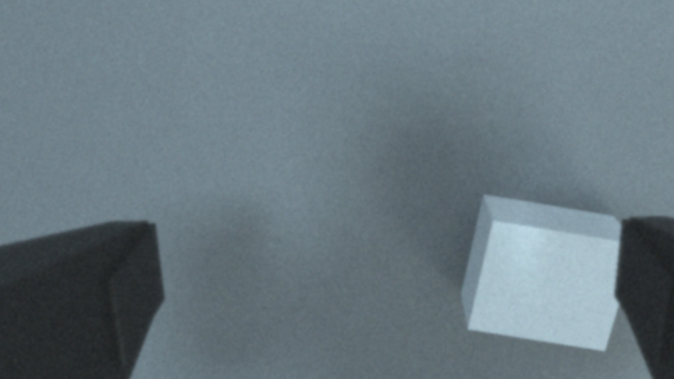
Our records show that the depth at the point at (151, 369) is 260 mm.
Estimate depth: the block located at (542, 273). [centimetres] Depth: 21.1 centimetres.
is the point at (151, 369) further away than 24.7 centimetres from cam yes
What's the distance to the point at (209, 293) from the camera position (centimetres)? That's 24.9 centimetres.
